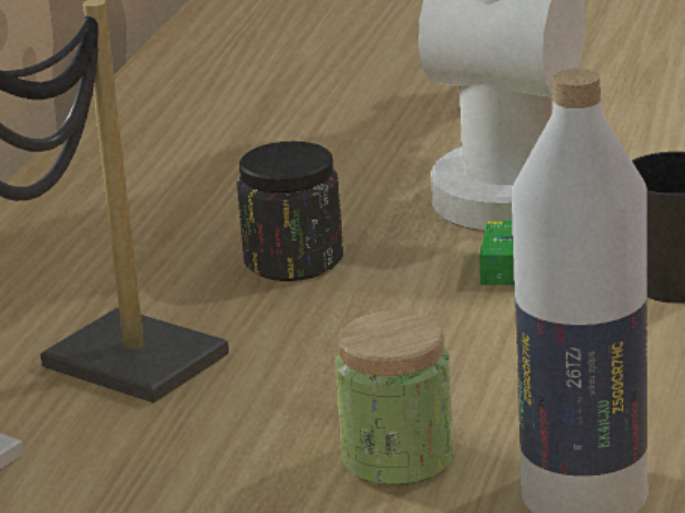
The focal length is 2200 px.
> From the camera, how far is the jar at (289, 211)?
1.84 m
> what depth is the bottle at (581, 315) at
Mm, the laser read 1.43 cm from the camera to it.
It looks closer to 1.43 m, so I'd double-check that 1.43 cm.
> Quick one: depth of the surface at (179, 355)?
1.73 m
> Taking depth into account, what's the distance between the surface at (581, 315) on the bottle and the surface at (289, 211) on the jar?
0.46 m
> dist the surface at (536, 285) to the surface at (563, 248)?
0.04 m
